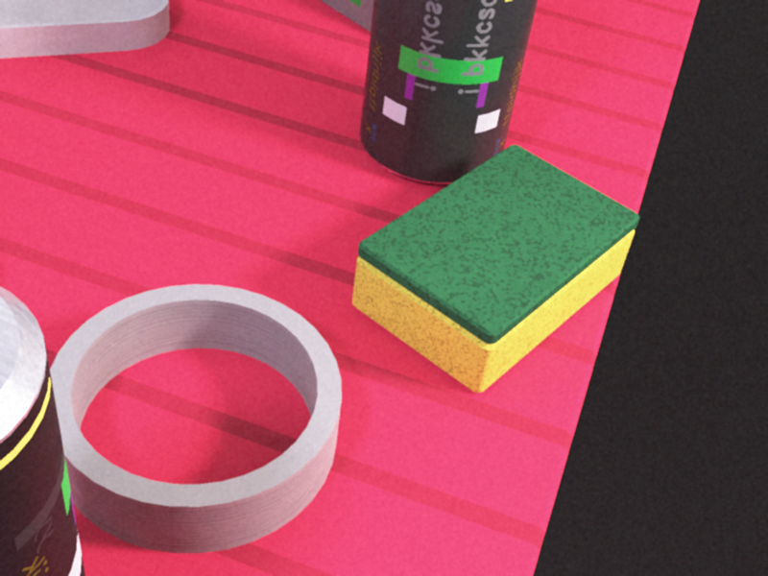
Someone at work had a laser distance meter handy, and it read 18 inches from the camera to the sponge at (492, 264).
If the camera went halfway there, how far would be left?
Going by the figure you gave, it's 9 inches.
